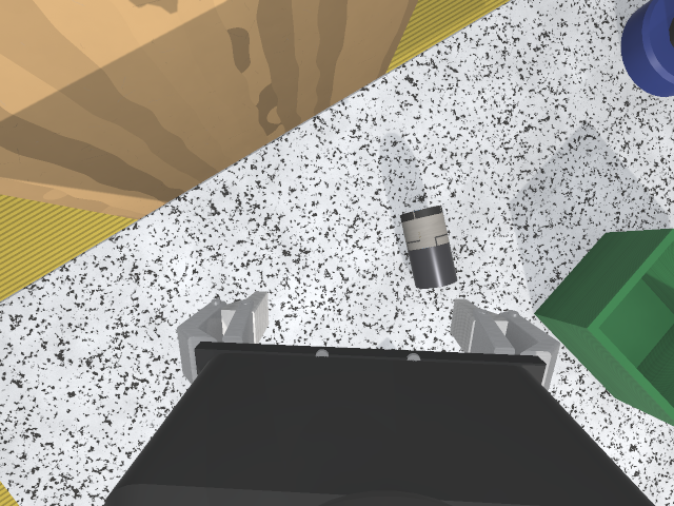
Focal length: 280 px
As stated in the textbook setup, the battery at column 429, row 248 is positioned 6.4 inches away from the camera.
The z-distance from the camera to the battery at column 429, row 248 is 6.4 inches.
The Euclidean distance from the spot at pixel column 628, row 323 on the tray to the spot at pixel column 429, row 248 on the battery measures 6.6 inches.
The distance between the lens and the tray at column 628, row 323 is 7.9 inches.
